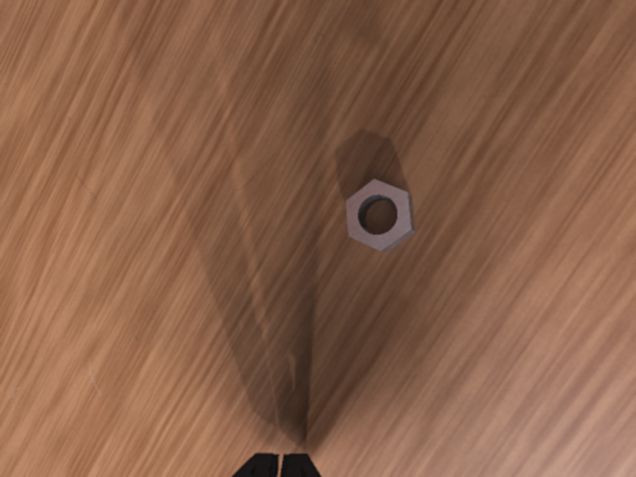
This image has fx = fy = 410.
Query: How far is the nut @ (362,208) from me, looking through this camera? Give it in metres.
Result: 0.108 m.
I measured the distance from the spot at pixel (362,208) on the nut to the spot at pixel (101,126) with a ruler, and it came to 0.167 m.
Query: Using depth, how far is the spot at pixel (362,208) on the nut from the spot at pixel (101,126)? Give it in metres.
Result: 0.167 m.
